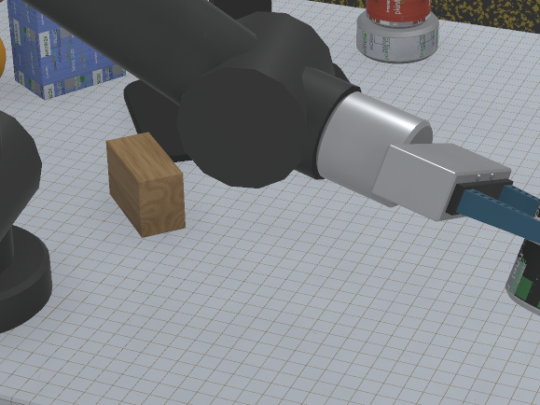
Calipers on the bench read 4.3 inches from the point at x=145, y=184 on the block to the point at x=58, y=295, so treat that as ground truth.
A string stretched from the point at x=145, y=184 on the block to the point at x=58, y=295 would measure 4.3 inches.
